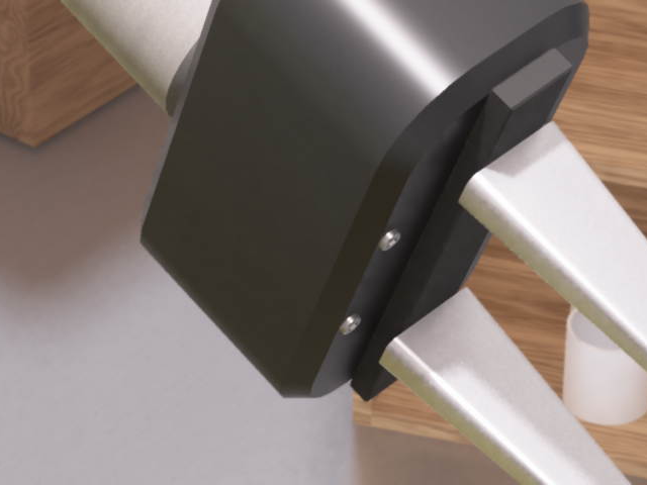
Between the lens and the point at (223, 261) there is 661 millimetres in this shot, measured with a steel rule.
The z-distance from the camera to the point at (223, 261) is 661 millimetres.
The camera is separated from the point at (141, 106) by 3032 millimetres.
